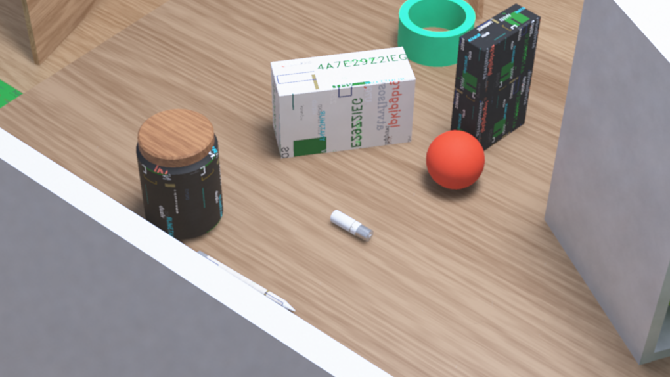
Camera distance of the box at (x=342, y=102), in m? 1.31 metres.
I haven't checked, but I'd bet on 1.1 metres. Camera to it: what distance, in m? 1.31 metres.
